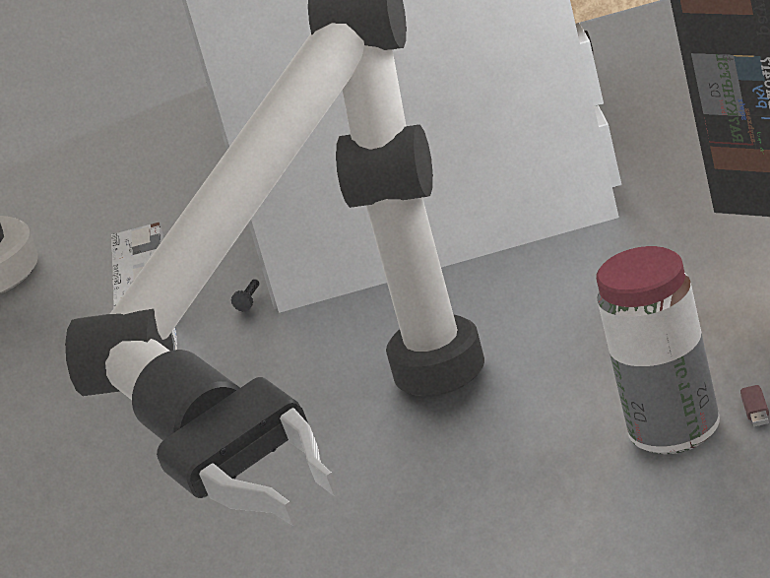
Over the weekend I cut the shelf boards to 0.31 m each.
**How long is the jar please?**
0.16 m.

